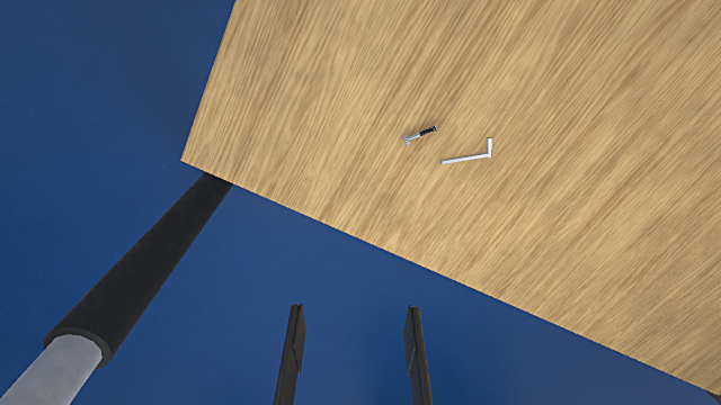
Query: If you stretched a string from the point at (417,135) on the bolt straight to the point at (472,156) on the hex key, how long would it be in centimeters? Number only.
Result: 7.6
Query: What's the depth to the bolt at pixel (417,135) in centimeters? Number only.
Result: 39.7
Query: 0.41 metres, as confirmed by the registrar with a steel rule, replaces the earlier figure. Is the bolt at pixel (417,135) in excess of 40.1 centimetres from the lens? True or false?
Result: true
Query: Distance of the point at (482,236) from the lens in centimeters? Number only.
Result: 49.1
